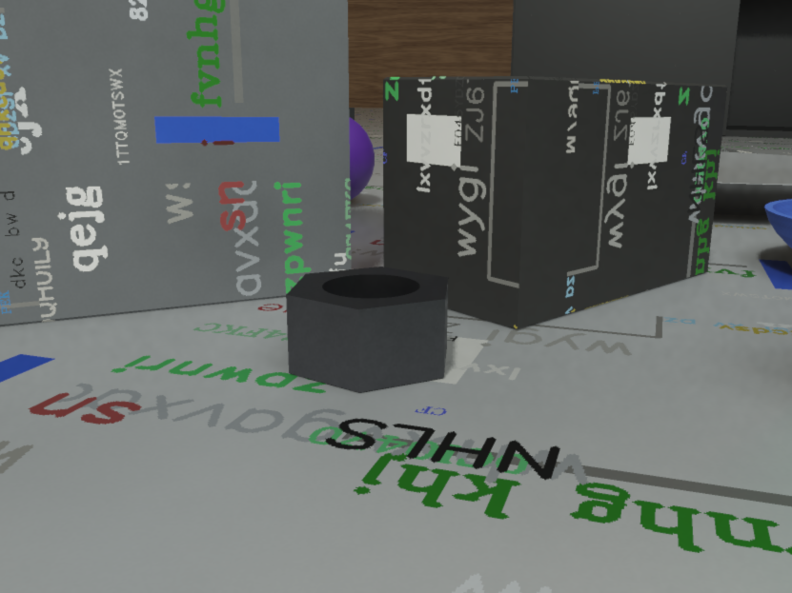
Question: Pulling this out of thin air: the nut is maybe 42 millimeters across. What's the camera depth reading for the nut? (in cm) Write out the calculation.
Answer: Actual span ~ 3.9 cm
Edge pixels: (287, 329), (446, 329)
Span in pixels = 446 - 287 = 159 px
Focal length ~ 750 px
Depth = focal length * actual span / span in pixels = 750 * 3.9 / 159 = 18.4 cm
